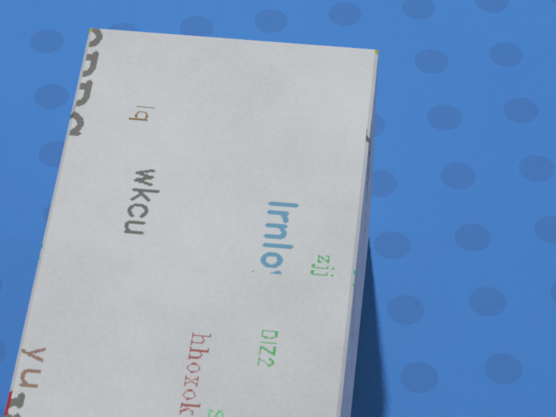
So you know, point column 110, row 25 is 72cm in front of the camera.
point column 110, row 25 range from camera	72cm
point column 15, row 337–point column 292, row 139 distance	11.4cm
